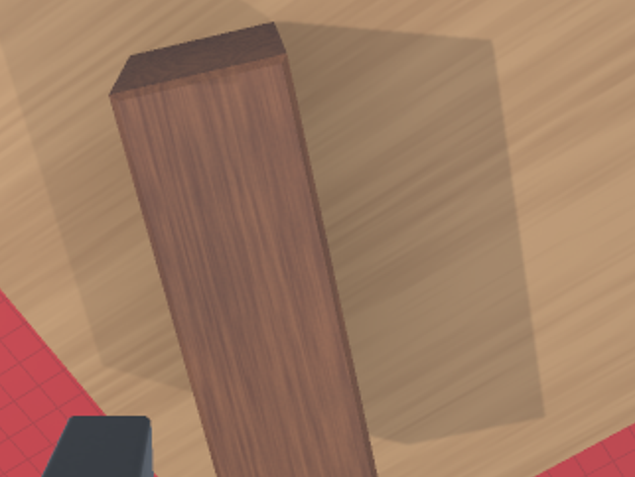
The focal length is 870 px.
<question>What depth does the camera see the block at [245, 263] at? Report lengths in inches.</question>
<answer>6.7 inches.</answer>
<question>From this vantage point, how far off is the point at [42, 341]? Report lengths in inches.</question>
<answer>8.7 inches.</answer>
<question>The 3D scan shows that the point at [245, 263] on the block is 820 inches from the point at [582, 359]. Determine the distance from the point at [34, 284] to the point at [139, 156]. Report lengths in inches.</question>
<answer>2.8 inches.</answer>
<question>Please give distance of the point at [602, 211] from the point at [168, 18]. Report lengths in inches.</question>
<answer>4.5 inches.</answer>
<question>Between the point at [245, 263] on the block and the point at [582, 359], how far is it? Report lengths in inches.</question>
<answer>It looks closer to 4.3 inches, so I'd double-check that 820 inches.</answer>
